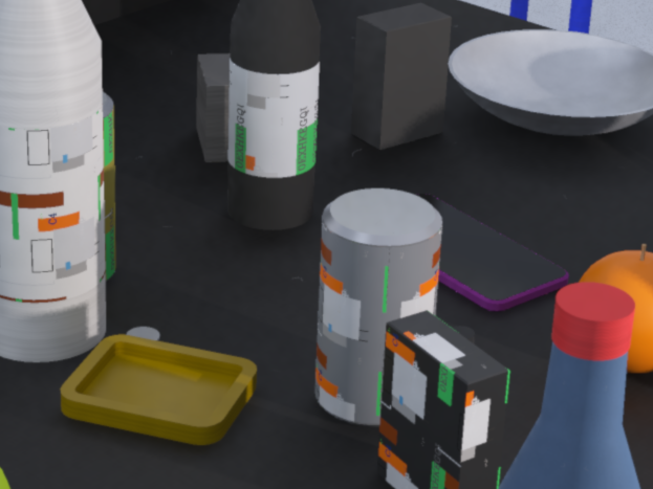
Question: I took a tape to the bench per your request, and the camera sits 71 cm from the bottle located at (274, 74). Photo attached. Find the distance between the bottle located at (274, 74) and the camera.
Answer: 71 cm

